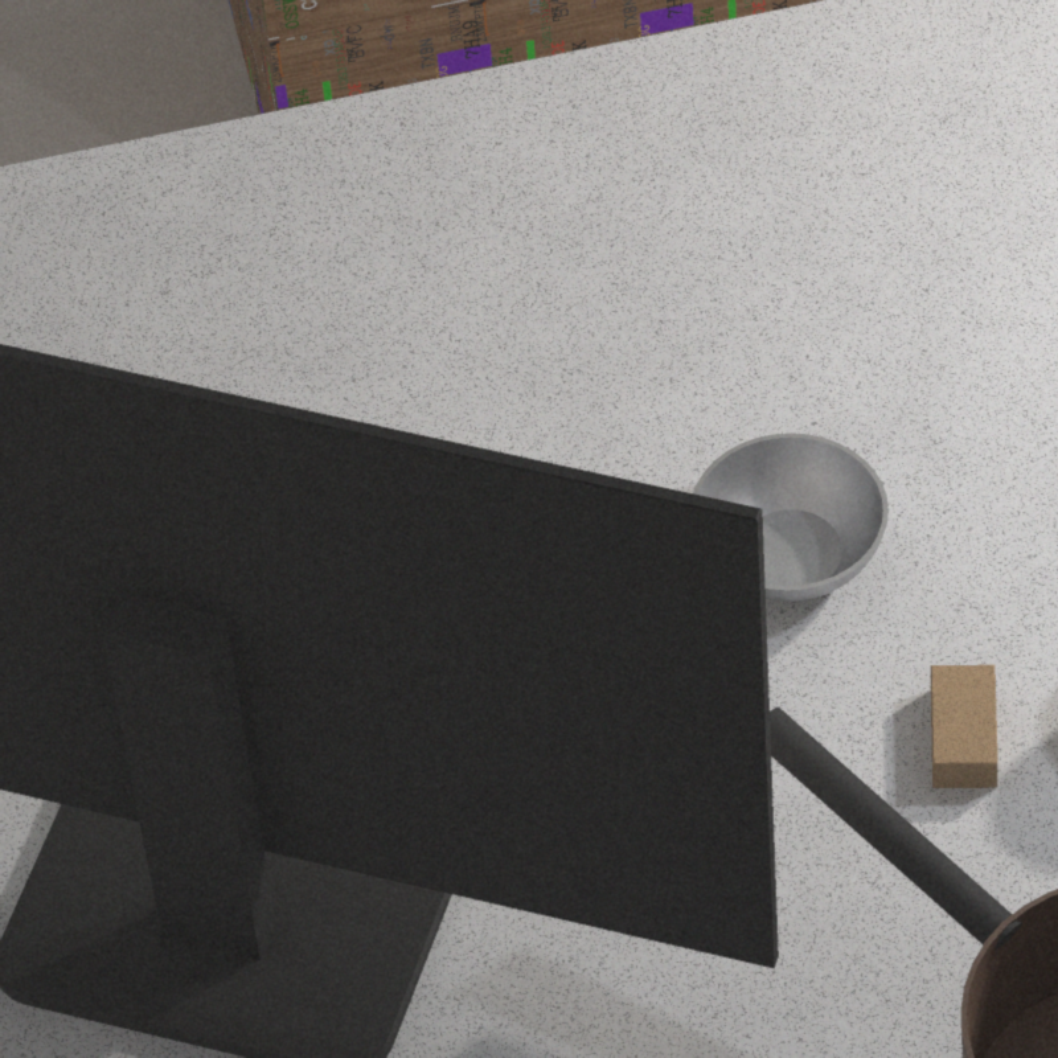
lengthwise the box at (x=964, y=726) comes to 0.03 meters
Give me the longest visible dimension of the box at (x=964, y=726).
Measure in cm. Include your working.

Real span = 3.0 cm (from the question)
No estimate is needed, so the answer is 3.0 cm.
